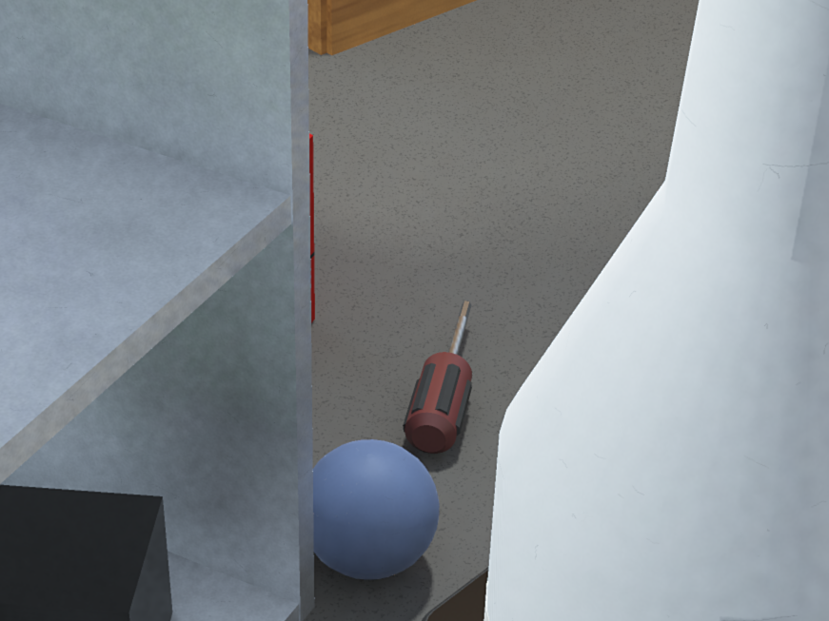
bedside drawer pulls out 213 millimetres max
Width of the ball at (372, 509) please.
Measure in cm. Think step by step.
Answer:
Distance ≈ 51.2 cm
Edge pixels: (313, 509), (439, 509)
Span in the image = 439 − 313 = 126 px
Focal length ≈ 1710 px
True span = distance × span in the image ÷ focal length = 51.2 × 126 ÷ 1710 = 3.8 cm
